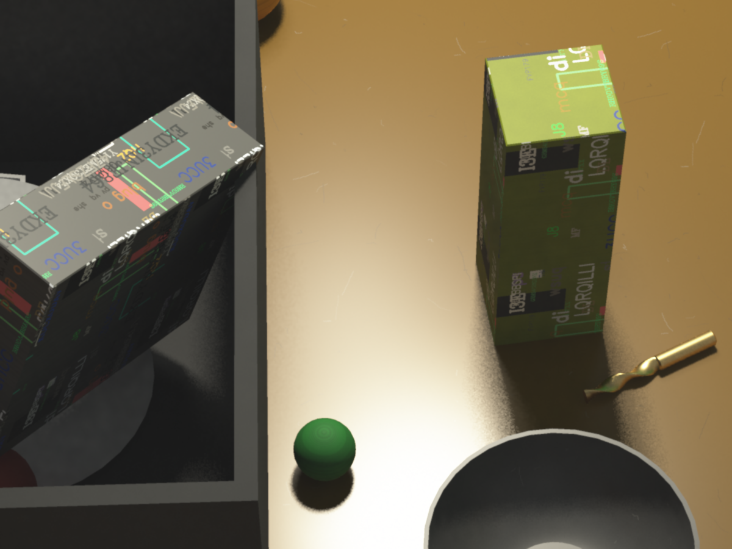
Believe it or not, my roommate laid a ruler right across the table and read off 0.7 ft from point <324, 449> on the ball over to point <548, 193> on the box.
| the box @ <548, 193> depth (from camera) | 5 ft. |
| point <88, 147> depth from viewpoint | 5.7 ft. |
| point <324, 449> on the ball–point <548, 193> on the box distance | 0.7 ft. |
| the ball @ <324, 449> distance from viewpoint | 5.1 ft. |
